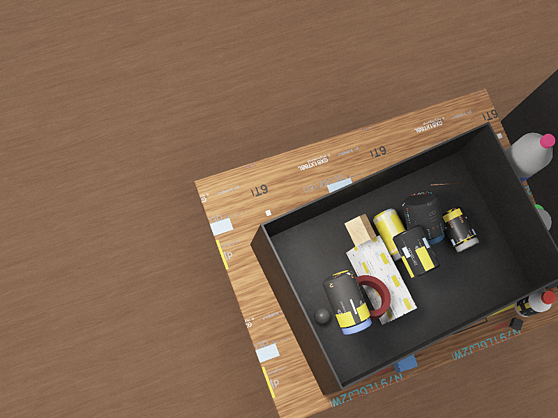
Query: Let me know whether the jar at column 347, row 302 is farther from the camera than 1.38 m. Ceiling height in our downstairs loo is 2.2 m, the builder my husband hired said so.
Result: Yes.
